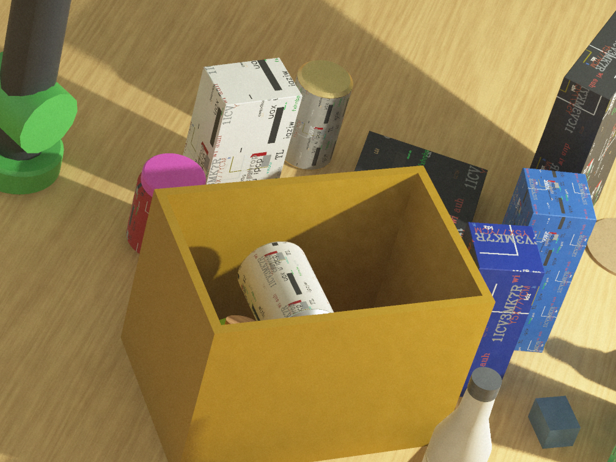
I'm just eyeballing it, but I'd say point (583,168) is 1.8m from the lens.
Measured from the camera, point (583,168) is 2.52m away.
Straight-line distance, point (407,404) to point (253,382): 0.2m.
